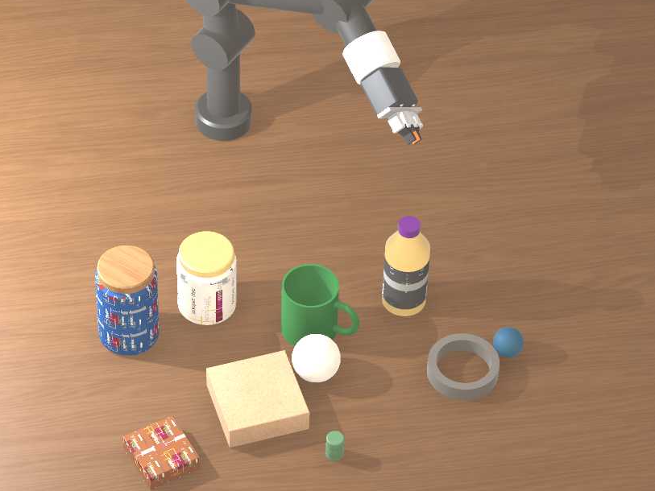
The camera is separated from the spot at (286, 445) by 3.53 m.
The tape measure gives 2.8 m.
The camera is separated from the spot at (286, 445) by 2.8 m.
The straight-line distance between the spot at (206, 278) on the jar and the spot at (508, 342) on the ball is 0.34 m.
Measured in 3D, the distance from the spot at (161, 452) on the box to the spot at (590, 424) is 0.47 m.
